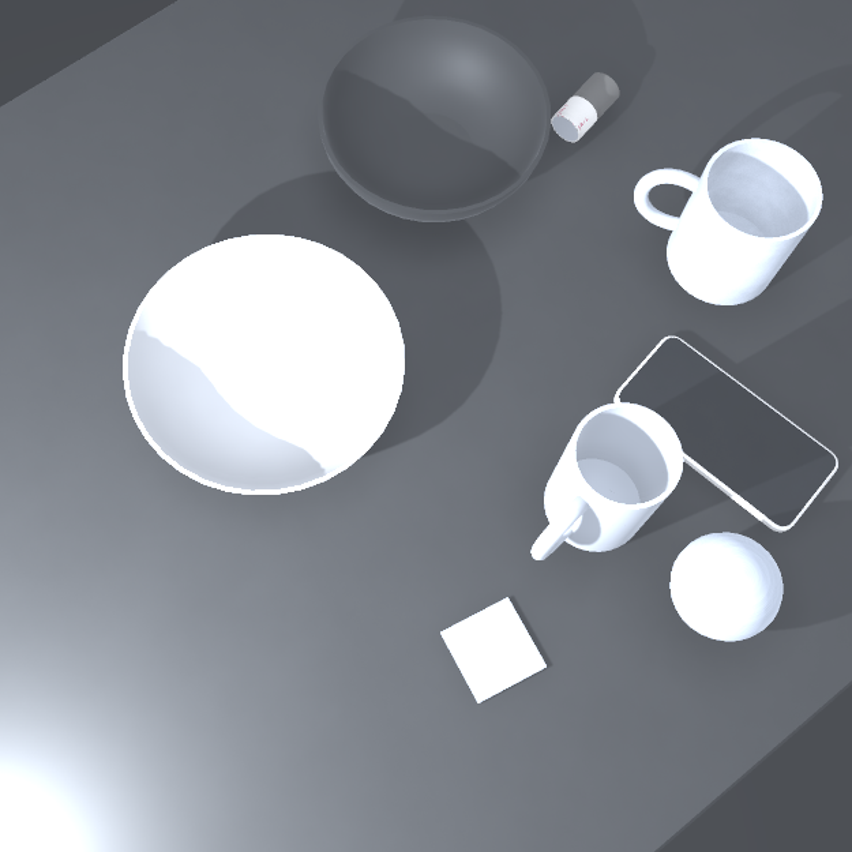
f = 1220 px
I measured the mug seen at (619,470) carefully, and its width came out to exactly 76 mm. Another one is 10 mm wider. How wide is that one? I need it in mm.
86 mm
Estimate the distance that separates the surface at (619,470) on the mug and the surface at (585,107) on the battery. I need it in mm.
about 331 mm
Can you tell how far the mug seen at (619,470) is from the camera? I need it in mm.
about 988 mm
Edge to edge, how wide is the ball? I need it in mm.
about 77 mm
